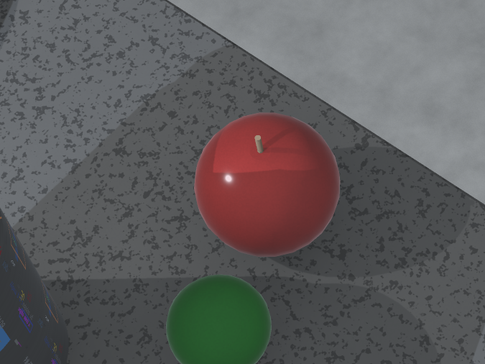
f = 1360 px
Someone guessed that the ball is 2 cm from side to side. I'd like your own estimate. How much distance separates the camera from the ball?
approx. 53.9 cm

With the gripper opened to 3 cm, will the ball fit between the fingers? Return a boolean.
false

